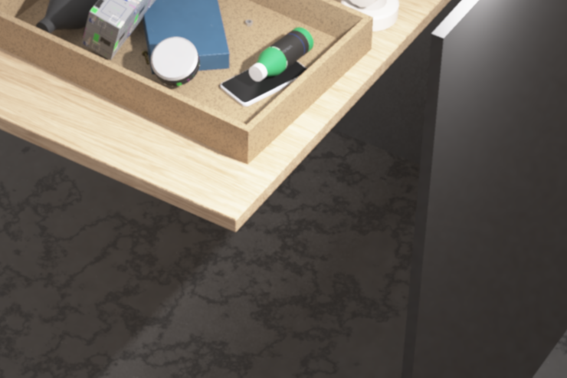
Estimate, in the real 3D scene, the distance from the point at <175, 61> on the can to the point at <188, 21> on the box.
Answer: 15 centimetres
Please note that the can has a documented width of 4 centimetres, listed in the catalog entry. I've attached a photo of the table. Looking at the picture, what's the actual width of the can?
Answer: 4 centimetres
